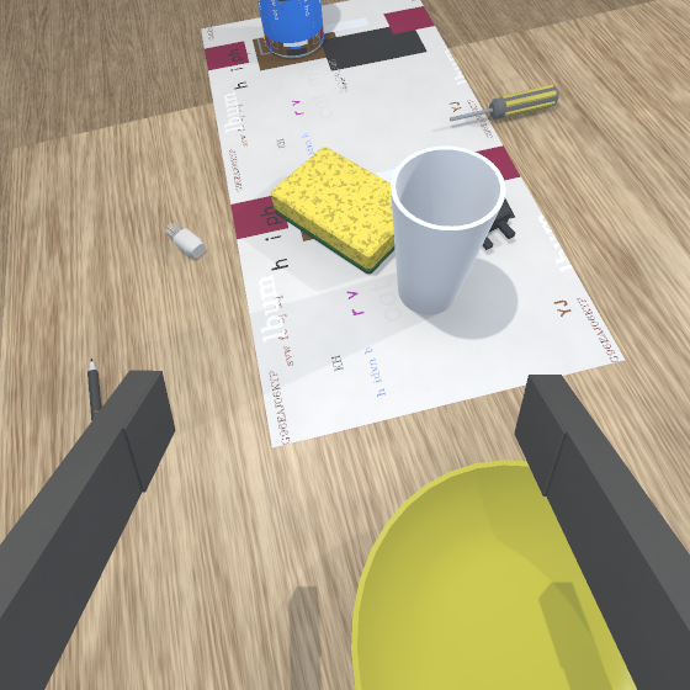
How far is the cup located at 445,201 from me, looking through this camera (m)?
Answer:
0.321 meters.
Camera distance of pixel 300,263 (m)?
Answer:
0.391 meters.
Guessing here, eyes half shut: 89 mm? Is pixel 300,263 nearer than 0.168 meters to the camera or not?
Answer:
Nope.
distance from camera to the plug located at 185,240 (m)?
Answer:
0.389 meters.
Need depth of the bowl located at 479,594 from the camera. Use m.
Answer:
0.273 meters.
